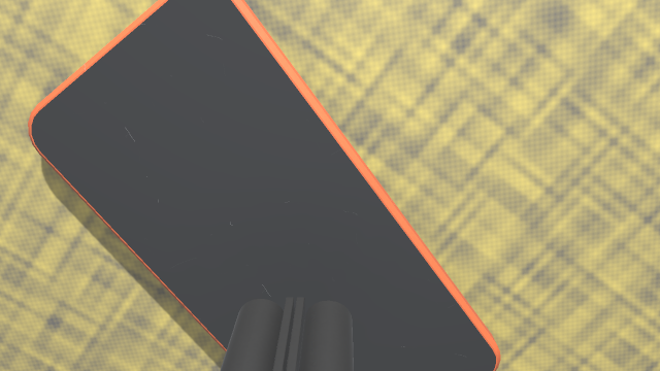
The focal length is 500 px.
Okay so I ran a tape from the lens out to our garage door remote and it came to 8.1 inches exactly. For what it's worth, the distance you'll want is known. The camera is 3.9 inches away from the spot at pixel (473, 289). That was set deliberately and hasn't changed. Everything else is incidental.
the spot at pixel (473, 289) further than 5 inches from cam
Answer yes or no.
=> No.
